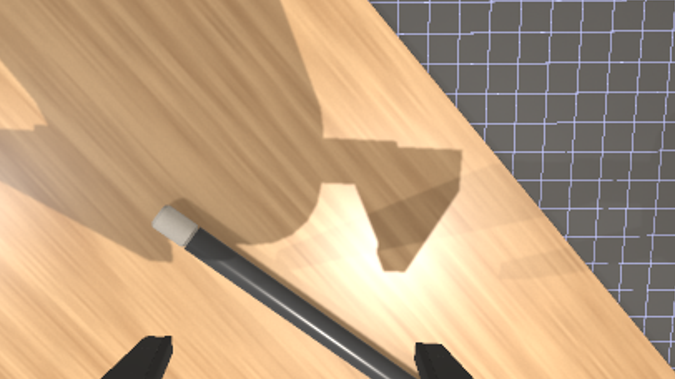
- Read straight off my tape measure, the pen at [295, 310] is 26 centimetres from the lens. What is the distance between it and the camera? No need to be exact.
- 26 centimetres
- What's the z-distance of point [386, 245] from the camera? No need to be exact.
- approximately 27 centimetres
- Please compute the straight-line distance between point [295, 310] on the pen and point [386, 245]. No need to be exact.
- approximately 5 centimetres
